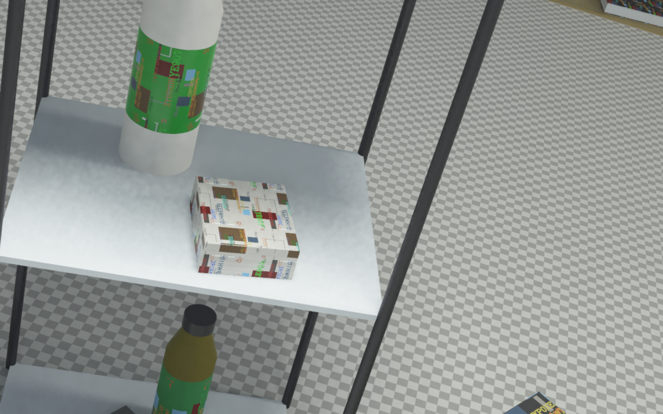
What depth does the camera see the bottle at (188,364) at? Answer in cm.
Around 104.7 cm.
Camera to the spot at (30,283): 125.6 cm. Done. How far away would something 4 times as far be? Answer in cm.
502.4 cm.
